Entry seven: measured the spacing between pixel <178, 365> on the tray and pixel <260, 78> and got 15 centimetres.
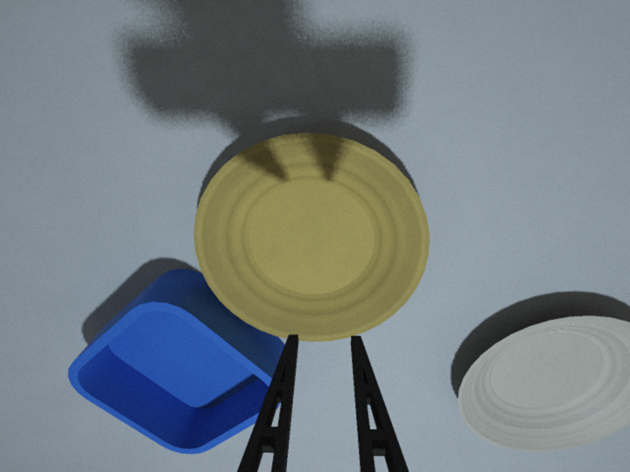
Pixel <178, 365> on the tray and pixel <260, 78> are 15 centimetres apart.
